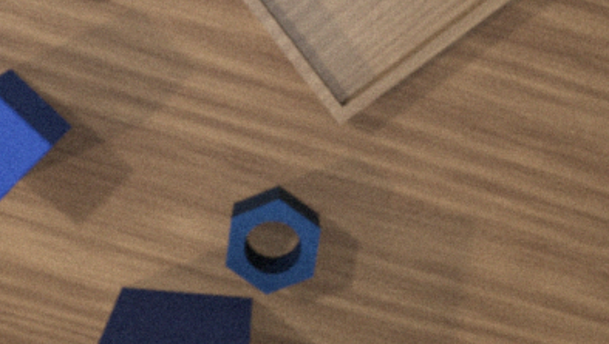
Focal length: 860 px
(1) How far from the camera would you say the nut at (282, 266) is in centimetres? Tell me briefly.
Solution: Estimated at 25.3cm.
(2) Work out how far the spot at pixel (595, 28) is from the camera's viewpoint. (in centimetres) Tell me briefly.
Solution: Roughly 24.5cm from the viewpoint.
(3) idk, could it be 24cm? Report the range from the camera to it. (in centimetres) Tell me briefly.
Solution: 24.5cm, roughly.
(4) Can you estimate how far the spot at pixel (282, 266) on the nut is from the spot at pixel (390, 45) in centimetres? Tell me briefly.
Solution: The distance is about 7.1cm.
